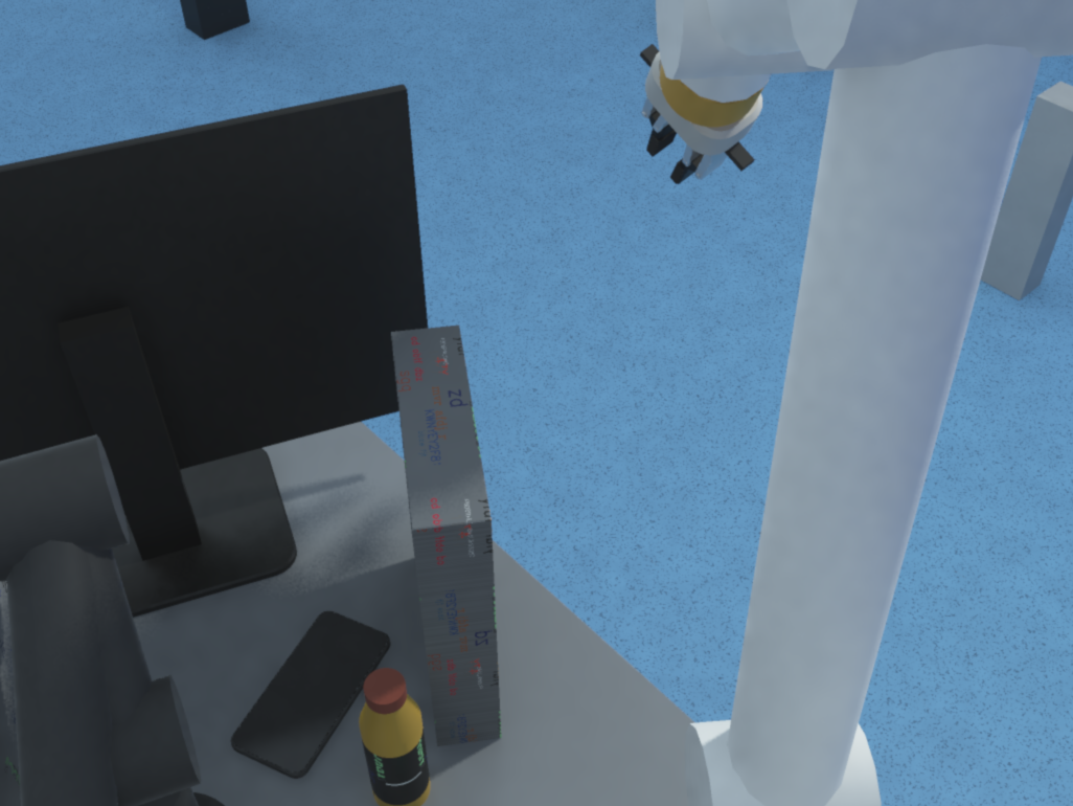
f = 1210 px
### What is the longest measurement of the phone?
approximately 146 millimeters

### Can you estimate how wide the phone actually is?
approximately 71 millimeters

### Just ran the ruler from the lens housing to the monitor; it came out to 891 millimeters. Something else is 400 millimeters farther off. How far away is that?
1291 millimeters

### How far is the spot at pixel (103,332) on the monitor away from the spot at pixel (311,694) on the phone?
approximately 327 millimeters

